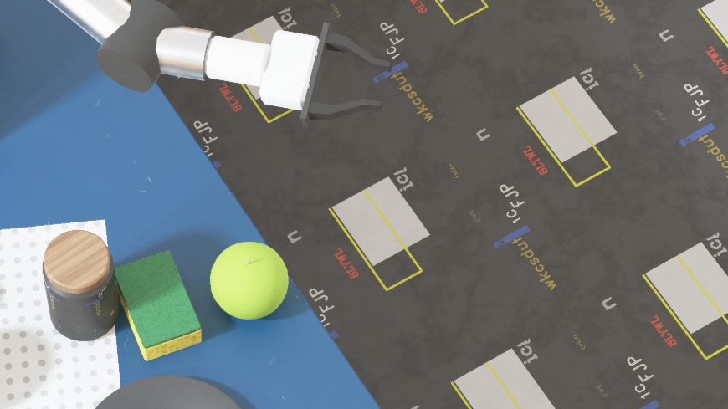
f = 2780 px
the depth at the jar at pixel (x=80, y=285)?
2.83 m

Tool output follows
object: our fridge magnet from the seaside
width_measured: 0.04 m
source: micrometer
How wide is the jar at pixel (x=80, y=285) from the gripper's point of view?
0.07 m

